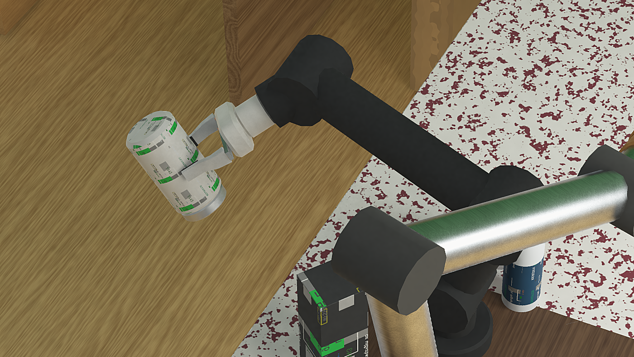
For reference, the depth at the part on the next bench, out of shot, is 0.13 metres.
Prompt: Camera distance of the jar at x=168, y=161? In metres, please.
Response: That's 2.76 meters.

